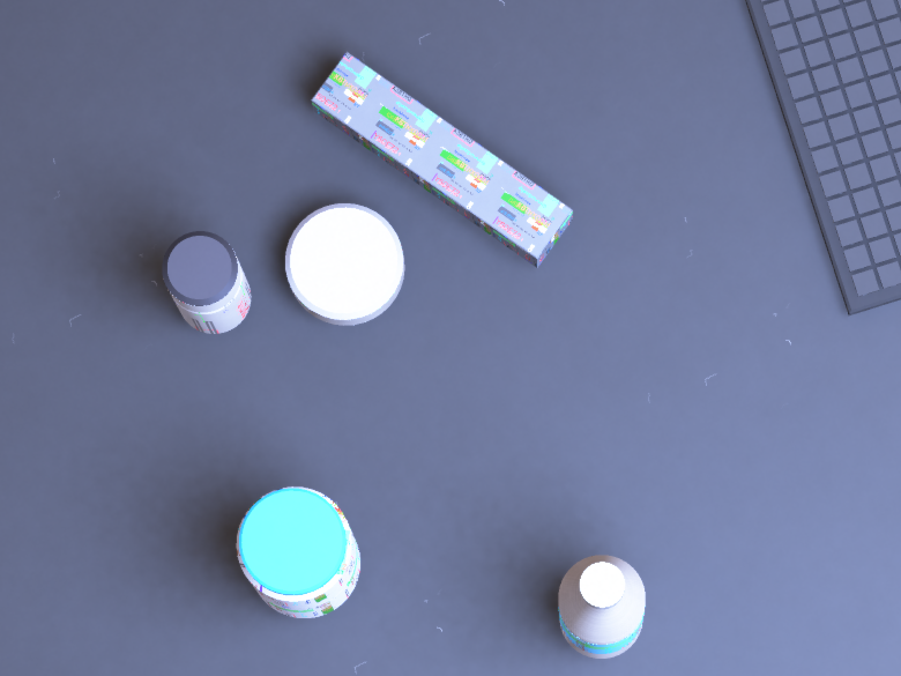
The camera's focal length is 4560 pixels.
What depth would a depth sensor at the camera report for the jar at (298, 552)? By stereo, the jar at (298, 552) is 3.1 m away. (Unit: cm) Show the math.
Depth = 310.0 cm (given)
So the depth is 310.0 cm.
